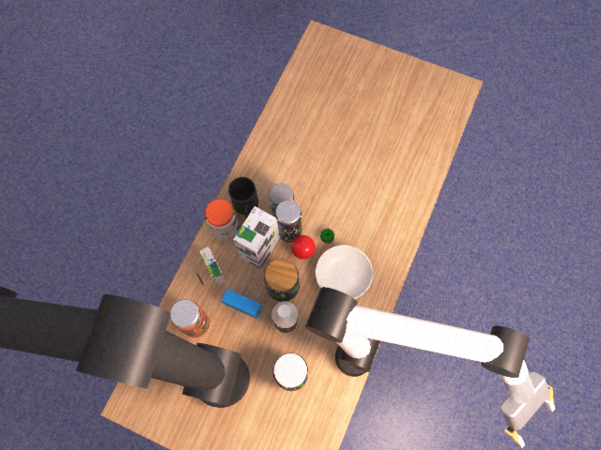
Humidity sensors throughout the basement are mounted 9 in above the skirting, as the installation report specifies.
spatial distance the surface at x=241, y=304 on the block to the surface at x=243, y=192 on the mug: 13 in
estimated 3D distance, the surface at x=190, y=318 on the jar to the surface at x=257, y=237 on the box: 10 in
